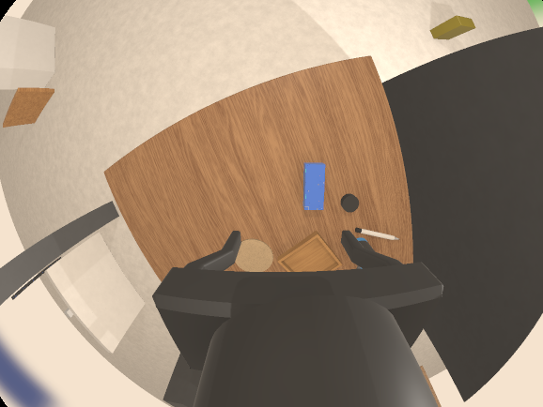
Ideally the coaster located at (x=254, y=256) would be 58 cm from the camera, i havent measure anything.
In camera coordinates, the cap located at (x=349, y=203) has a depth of 42.9 cm.
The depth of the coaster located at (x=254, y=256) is 49.3 cm.
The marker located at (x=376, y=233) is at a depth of 45.5 cm.
